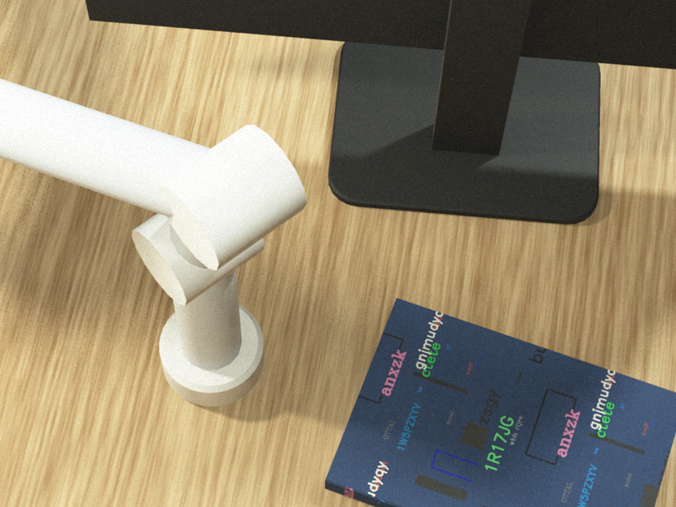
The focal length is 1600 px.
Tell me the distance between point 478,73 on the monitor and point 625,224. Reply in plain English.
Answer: Roughly 19 cm in a straight line.
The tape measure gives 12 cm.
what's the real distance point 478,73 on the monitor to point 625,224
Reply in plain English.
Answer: Straight line: 12 cm.
